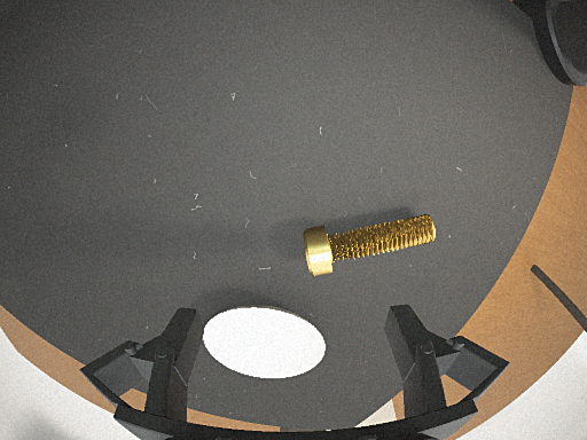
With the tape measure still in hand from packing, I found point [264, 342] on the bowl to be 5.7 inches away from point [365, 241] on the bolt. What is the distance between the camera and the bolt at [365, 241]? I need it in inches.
6
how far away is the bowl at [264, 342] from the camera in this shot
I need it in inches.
8.7
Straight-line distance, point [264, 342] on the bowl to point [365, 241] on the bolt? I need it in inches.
5.7
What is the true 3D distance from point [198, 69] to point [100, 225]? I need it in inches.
6.1
